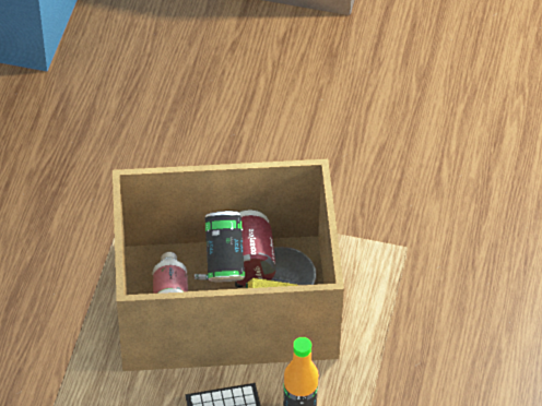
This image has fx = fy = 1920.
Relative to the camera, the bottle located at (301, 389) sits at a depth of 335cm.
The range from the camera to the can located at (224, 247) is 348cm.
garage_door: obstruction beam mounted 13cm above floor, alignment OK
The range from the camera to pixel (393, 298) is 365cm.
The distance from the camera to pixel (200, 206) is 363cm.
